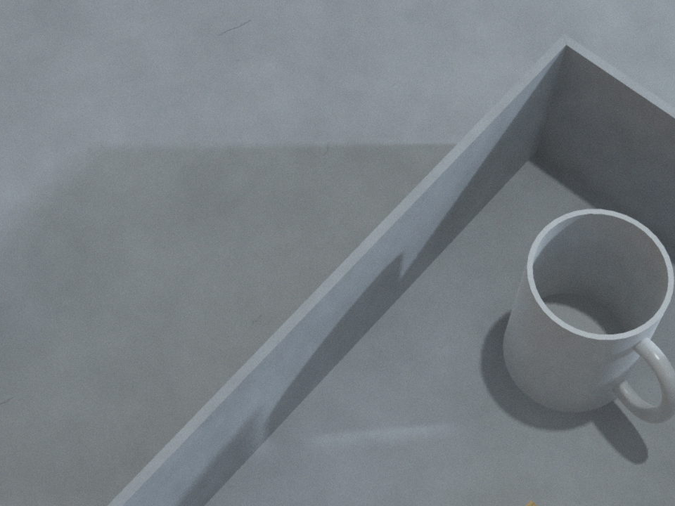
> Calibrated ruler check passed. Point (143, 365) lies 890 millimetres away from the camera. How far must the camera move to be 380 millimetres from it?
510 millimetres
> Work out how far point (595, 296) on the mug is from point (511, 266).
54 millimetres
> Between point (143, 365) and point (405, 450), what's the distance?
164 millimetres
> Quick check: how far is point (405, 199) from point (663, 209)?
189 millimetres
